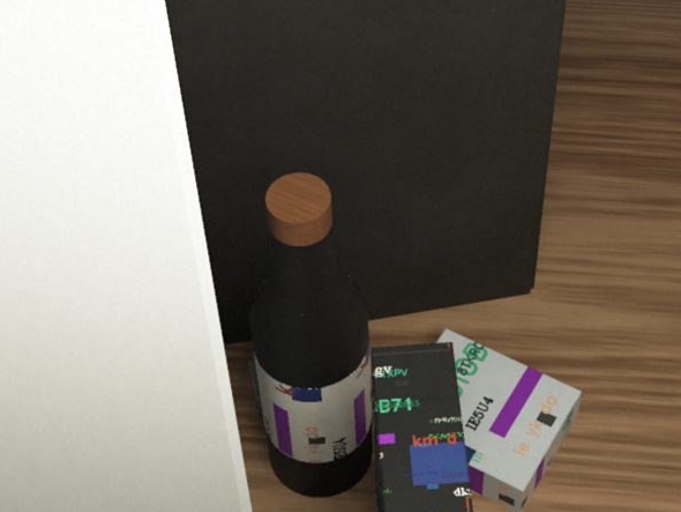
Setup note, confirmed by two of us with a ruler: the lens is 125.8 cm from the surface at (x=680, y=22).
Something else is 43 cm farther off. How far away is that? 168.8 cm.
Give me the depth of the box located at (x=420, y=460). Approximately 77.1 cm.
